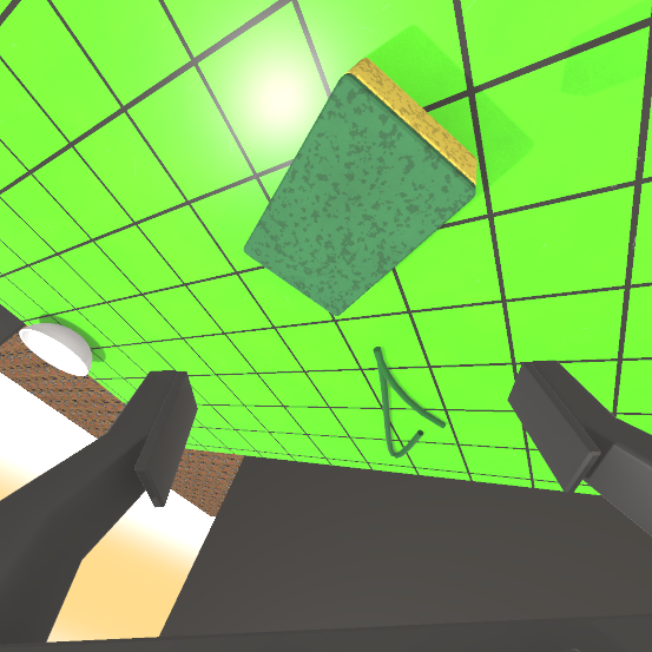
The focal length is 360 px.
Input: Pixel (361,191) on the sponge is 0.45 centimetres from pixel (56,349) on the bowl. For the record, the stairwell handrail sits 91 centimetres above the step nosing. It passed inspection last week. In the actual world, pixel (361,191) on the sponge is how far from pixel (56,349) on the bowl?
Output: About 46.7 centimetres, going by the photo. Is 0.45 centimetres a typo?
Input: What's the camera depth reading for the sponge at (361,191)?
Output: Around 15.7 centimetres.
